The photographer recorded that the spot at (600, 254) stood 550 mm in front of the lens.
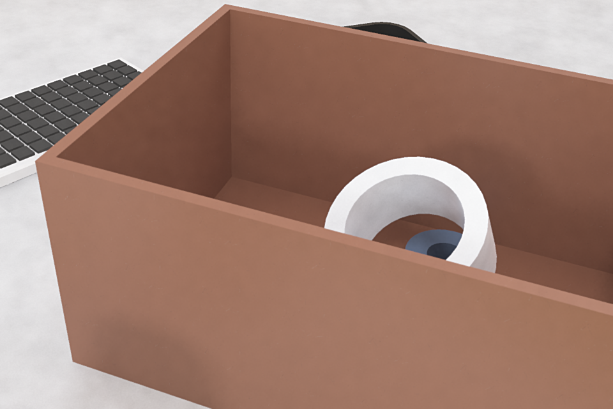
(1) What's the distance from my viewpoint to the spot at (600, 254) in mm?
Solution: 550
